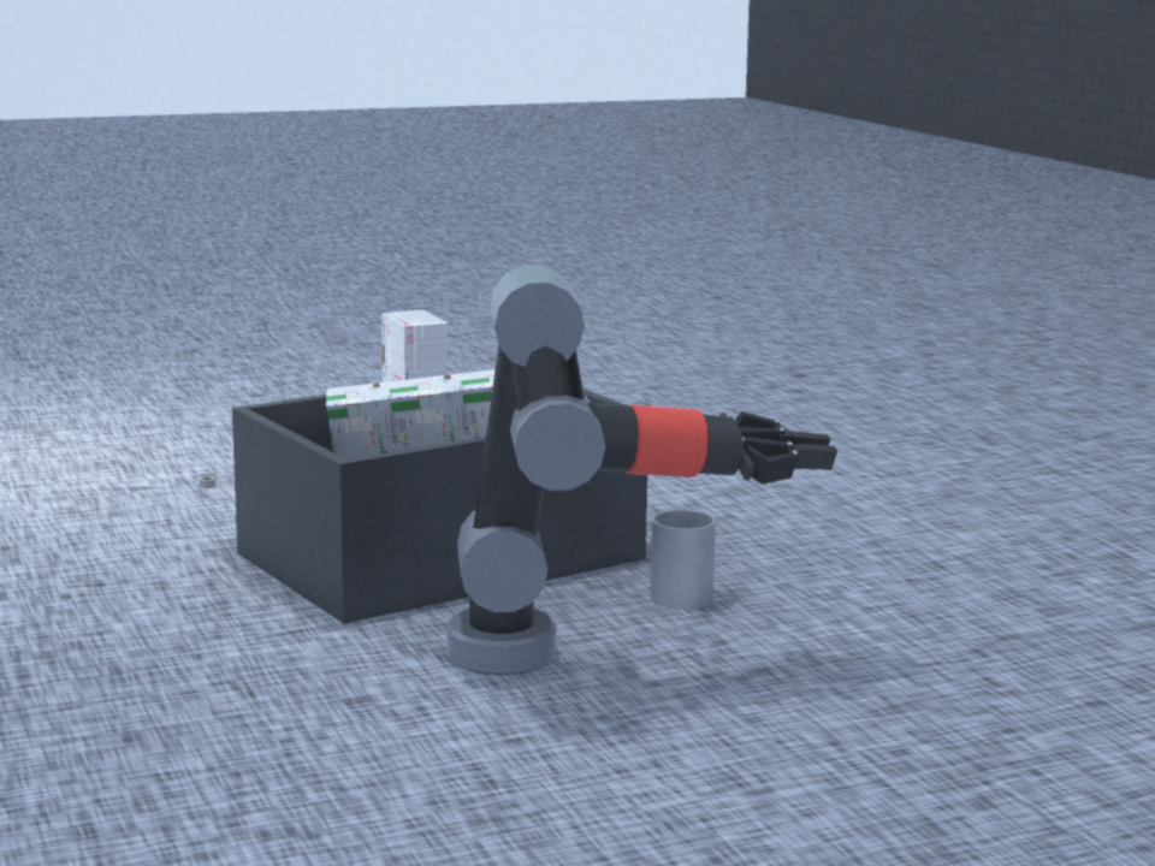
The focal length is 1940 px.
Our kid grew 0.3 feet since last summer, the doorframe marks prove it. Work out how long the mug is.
0.4 feet
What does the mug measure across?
0.2 feet
